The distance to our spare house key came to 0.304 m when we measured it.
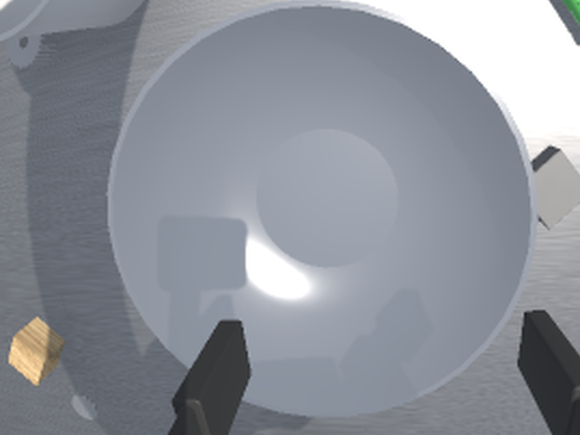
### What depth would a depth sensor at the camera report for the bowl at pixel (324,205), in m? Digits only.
0.246

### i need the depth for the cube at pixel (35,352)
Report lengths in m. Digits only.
0.29

